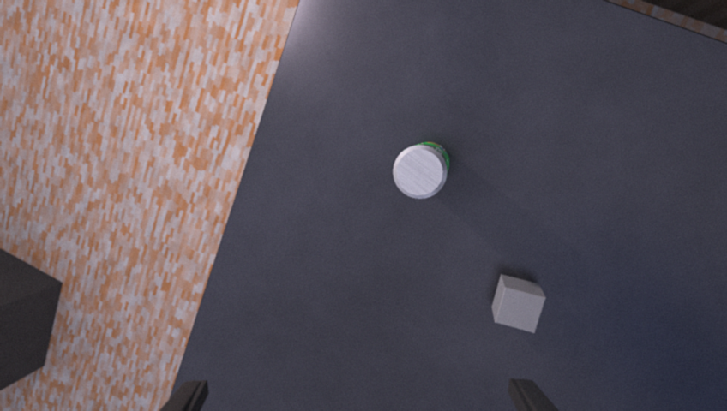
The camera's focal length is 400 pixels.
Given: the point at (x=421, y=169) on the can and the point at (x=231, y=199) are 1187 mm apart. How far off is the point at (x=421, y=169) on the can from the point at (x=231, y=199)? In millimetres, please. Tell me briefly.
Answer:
According to the information above, 1187 mm.
